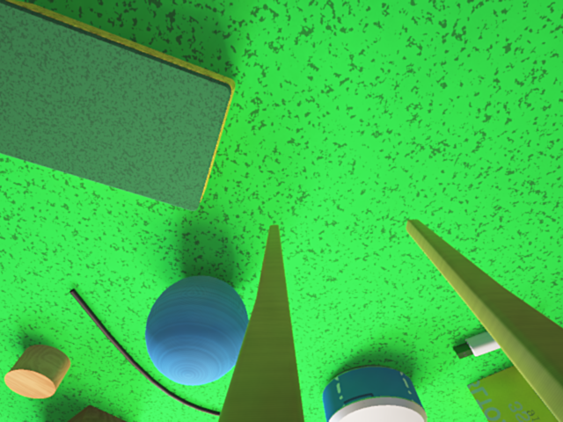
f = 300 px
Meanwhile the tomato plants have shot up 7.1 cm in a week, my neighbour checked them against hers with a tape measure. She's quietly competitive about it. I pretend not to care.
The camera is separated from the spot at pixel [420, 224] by 13.4 cm.
